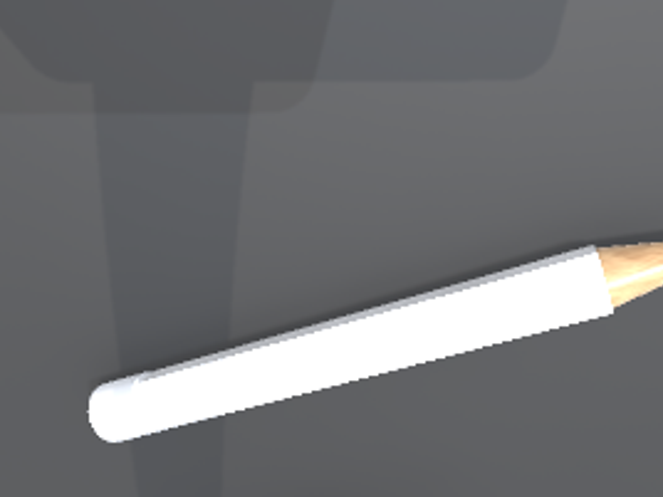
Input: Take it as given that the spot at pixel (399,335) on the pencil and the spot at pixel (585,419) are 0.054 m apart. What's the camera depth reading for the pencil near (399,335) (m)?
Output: Approximately 0.091 m.
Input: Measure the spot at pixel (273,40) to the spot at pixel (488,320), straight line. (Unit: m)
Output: Approximately 0.046 m.
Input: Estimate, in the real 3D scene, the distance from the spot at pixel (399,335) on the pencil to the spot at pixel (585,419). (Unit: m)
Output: 0.054 m.
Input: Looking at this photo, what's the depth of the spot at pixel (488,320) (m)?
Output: Approximately 0.086 m.
